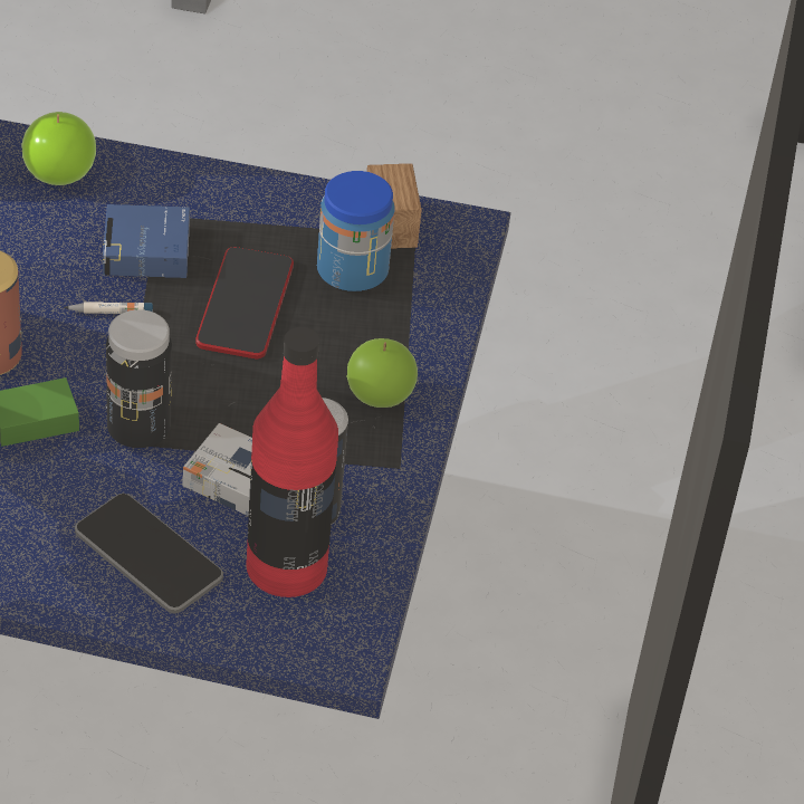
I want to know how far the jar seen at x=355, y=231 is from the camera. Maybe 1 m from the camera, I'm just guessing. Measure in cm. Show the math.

Physical span ≈ 12.4 cm
Opposite edges: (350, 291), (361, 170)
Apparent span = √((361 − 350)² + (291 − 170)²) = 121 px
Focal length ≈ 2580 px
Depth = focal length × physical span / apparent span = 2580 × 12.4 / 121 = 264.4 cm
